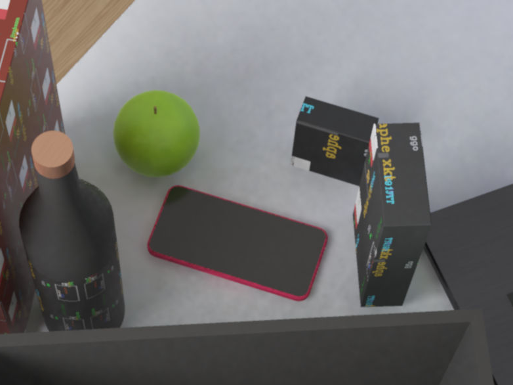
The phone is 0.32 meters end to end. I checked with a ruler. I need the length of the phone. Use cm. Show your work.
Real span ≈ 32.0 cm (your figure)
Answer: 32.0 cm
